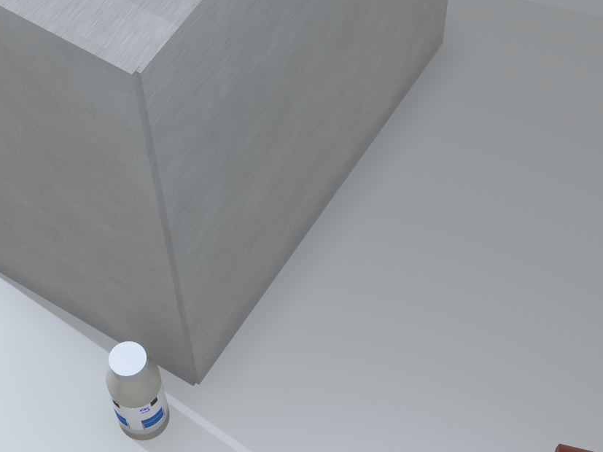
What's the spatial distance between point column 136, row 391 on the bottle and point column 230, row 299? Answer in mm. ~121 mm
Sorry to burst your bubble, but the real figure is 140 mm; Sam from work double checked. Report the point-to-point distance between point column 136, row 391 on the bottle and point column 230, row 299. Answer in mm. 140 mm
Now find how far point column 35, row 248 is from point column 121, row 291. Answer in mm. ~106 mm
